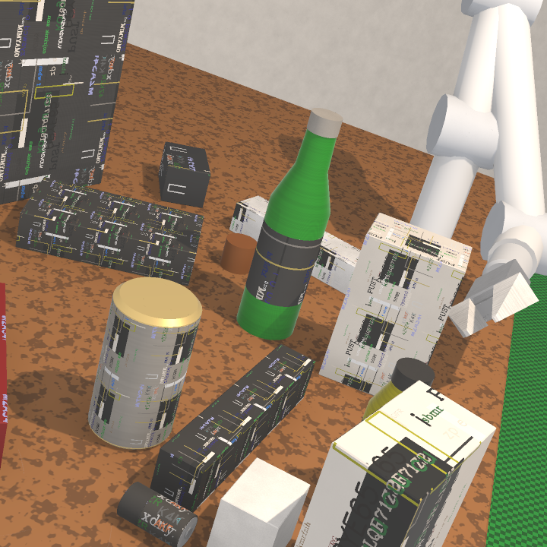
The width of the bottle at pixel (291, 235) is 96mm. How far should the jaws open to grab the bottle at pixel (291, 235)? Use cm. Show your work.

Real span = 9.6 cm, as given
There's nothing to calculate: the width is 9.6 cm.
